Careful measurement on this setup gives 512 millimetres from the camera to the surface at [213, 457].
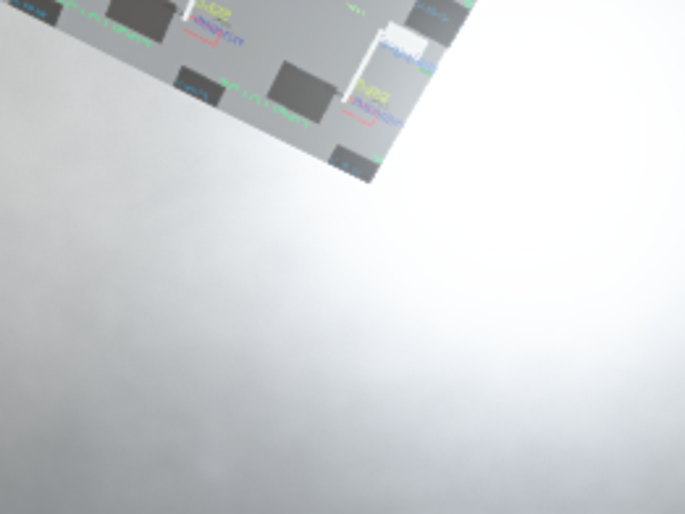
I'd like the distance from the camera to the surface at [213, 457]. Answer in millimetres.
512 millimetres
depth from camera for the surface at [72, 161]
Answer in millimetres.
445 millimetres
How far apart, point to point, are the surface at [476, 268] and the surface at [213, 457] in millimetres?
160 millimetres
